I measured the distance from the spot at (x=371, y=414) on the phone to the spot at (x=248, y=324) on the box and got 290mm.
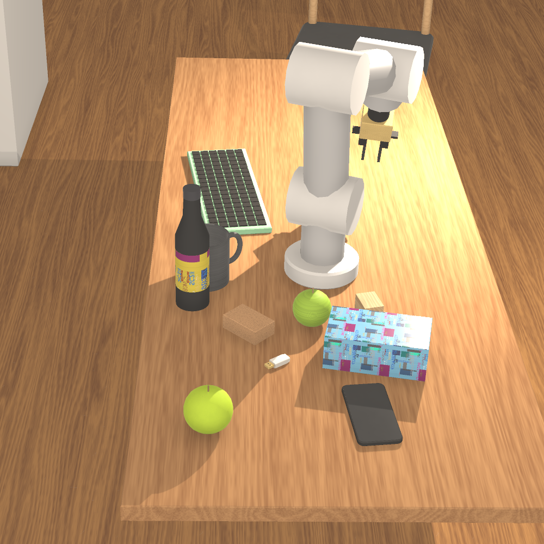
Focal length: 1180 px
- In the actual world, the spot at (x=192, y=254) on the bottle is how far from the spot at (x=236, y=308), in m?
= 0.12
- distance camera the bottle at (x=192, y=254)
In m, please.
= 2.03
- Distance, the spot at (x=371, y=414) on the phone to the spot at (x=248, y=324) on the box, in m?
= 0.29
